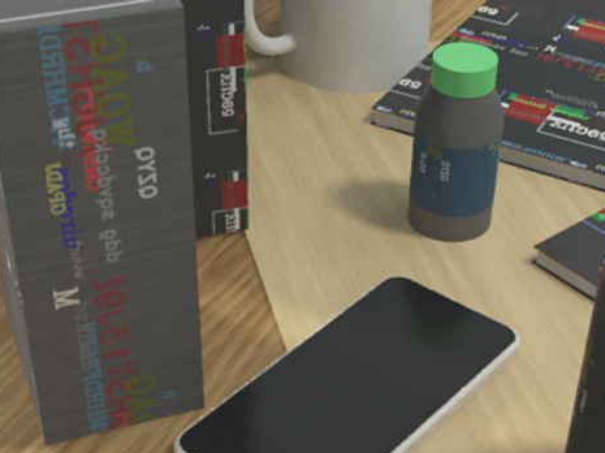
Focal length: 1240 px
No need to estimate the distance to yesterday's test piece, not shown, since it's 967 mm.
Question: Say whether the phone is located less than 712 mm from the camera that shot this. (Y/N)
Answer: Y.

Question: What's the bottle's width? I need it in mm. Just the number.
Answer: 41

